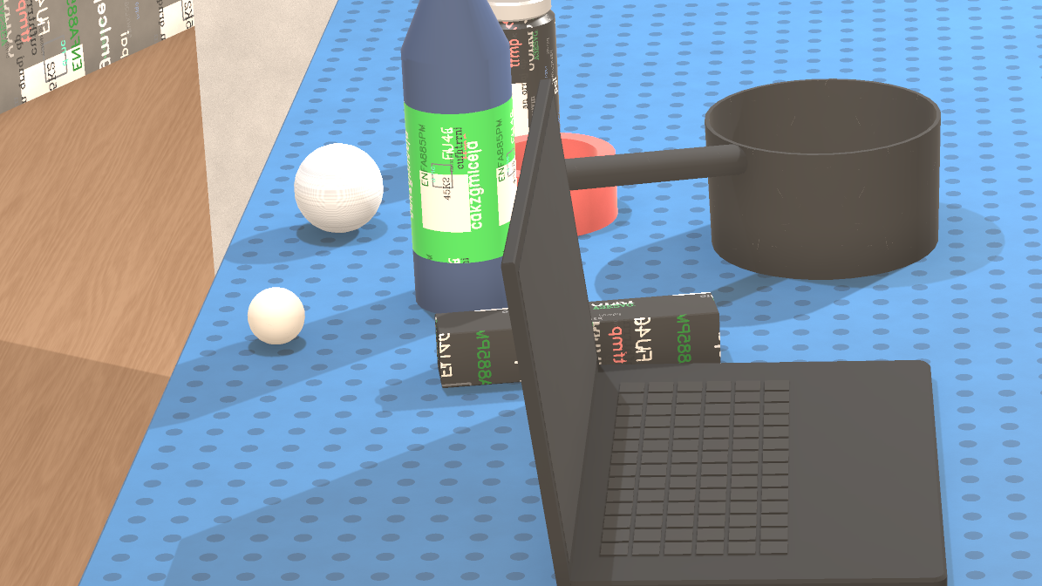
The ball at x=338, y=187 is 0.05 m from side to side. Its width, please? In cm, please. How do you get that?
Physical span = 5.0 cm (as stated)
Answer: 5.0 cm
